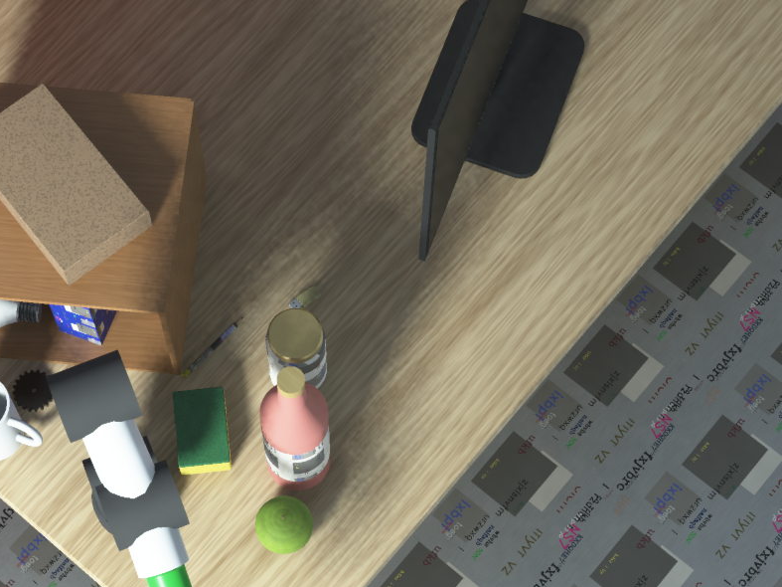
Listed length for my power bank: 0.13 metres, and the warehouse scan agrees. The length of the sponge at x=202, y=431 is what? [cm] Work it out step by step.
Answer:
Distance ≈ 243.9 cm
Edge pixels: (197, 389), (205, 472)
Apparent span = √((205 - 197)² + (472 - 389)²) = 83 px
Focal length ≈ 2070 px
Physical span = distance × apparent span / focal length = 243.9 × 83 / 2070 = 9.8 cm
